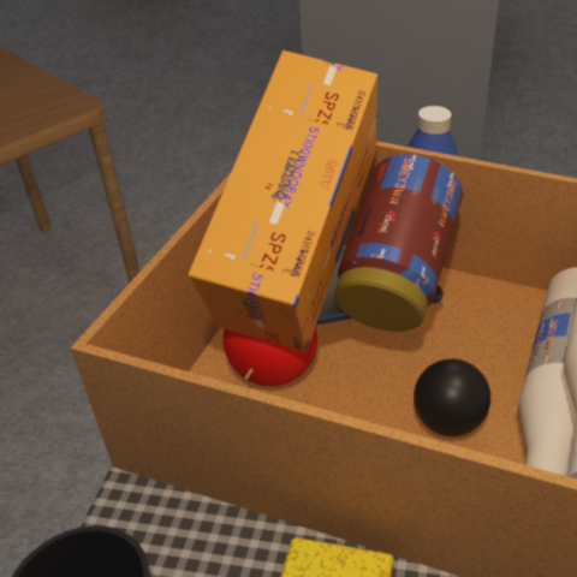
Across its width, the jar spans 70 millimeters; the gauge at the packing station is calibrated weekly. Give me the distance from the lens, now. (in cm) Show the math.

Actual span ≈ 7.0 cm (given)
Endpoints: (353, 226), (445, 257)
Span in the image = √((445 − 353)² + (257 − 226)²) = 97 px
Focal length ≈ 760 px
Distance = focal length × actual span ÷ span in the image = 760 × 7.0 ÷ 97 = 54.8 cm
